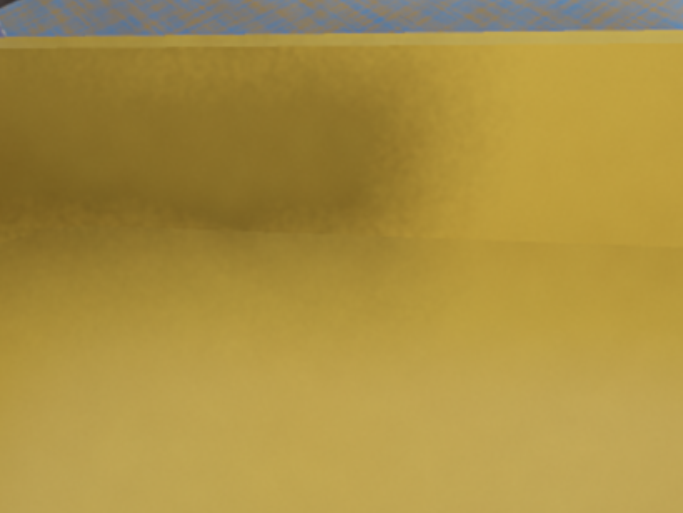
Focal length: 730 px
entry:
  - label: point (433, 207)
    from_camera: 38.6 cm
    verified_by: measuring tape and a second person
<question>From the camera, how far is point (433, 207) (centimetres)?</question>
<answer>No need to estimate: it's 38.6 cm.</answer>
